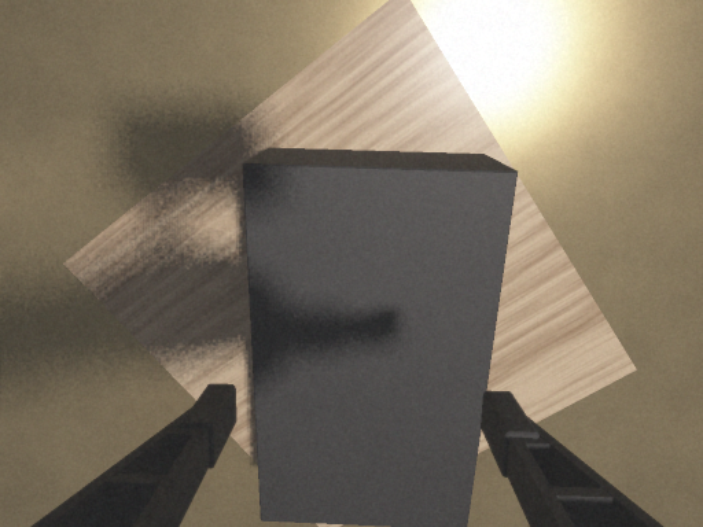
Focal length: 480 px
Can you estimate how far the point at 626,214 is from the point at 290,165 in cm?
20.6
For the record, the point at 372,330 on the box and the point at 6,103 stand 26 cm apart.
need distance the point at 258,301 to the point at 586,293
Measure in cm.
21.8
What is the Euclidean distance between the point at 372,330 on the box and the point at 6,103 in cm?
26
